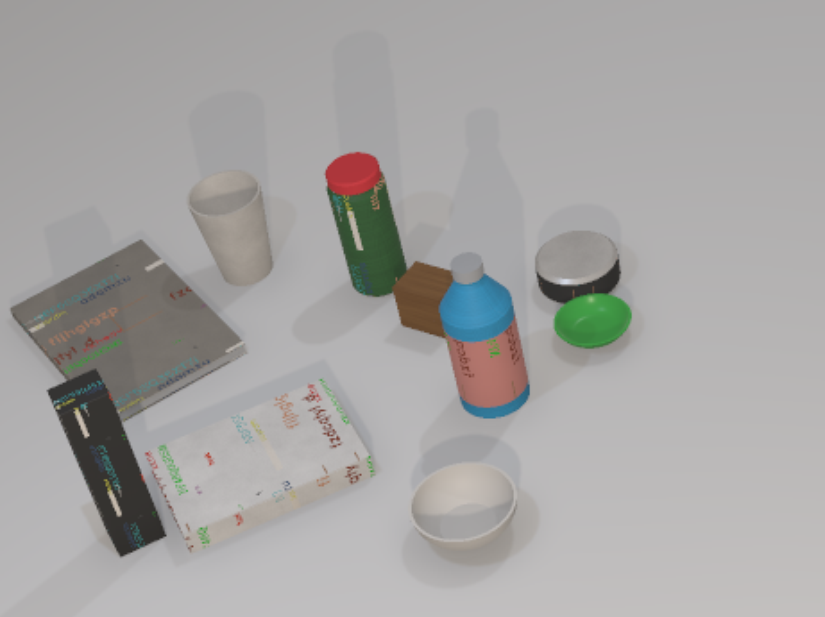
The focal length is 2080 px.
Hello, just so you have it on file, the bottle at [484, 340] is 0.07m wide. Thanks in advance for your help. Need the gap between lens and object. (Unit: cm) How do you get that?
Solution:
Physical size ≈ 7.0 cm (from the question)
Edges: (448, 342), (516, 327)
Size in the image = √((516 - 448)² + (342 - 327)²) = 70 px
Depth = focal length × physical size / size in the image = 2080 × 7.0 / 70 = 208.0 cm
